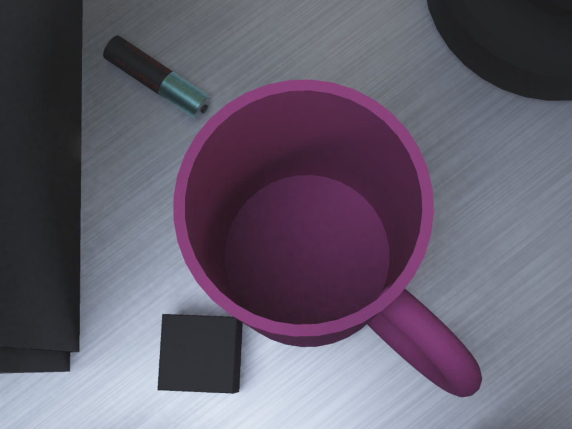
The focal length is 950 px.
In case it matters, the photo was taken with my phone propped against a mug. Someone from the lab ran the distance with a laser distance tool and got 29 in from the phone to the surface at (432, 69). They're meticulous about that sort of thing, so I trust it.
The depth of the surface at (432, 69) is 29 in.
